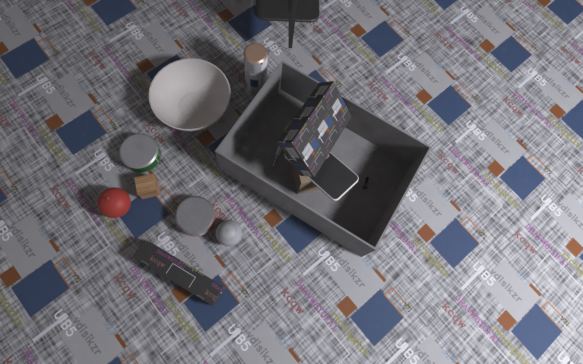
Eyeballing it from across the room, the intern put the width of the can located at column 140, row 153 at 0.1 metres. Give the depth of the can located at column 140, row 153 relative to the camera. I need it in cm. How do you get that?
Actual size ~ 8.4 cm
Edges: (126, 166), (154, 139)
Size in the image = sqrt((154 - 126)**2 + (166 - 139)**2) = 39 px
Focal length ~ 400 px
Depth = focal length * actual size / size in the image = 400 * 8.4 / 39 = 86.2 cm
